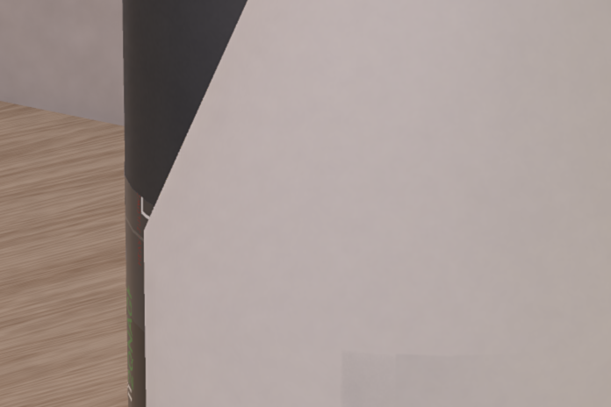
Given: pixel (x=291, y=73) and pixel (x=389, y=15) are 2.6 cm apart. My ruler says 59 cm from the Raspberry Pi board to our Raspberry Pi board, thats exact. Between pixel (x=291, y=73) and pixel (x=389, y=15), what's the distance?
2.6 cm
